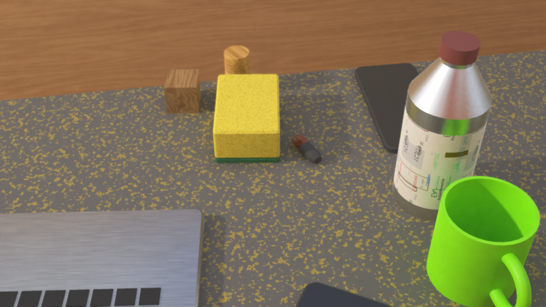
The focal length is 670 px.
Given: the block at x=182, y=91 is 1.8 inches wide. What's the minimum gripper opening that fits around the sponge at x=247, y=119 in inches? 3 inches wide.
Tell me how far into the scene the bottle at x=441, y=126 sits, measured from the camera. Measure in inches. The camera is 25.6 inches from the bottle at x=441, y=126.
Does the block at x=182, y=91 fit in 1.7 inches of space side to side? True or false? false
